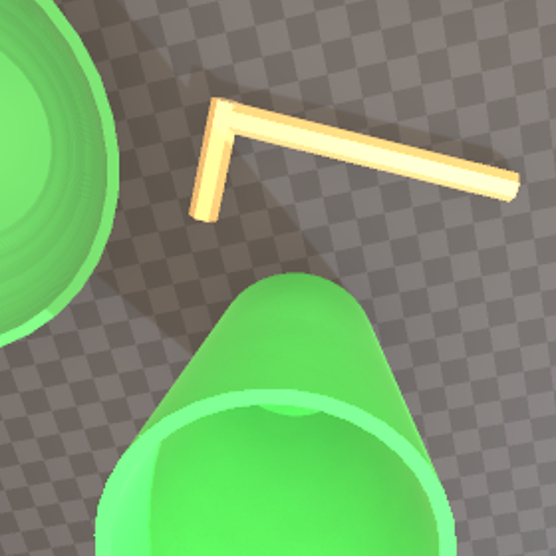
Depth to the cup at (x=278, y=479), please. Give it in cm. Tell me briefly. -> Maybe 23.2 centimetres.
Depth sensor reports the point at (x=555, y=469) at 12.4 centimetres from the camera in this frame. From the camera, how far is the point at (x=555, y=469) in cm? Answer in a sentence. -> It's 12.4 centimetres away.
